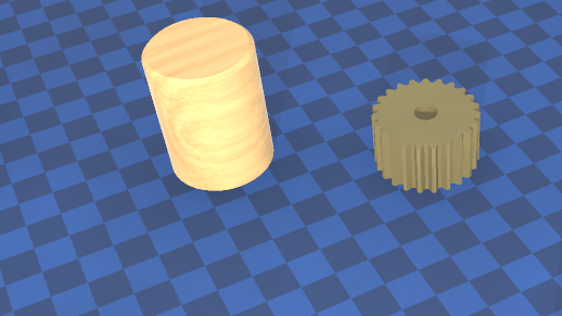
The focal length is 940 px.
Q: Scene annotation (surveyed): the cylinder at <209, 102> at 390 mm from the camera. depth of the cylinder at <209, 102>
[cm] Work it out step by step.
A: Depth: about 39.0 cm (as stated)
No estimate is needed, so the answer is 39.0 cm.
